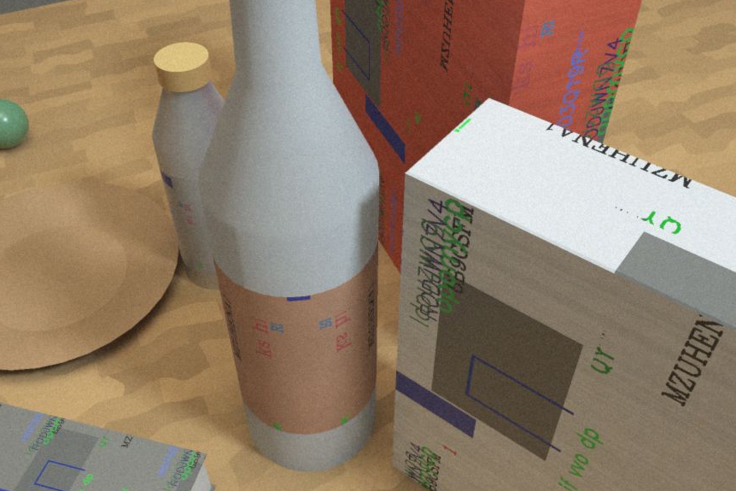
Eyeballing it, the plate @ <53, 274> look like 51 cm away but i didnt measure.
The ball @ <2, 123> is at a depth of 60.3 cm.
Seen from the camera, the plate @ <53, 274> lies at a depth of 52.7 cm.
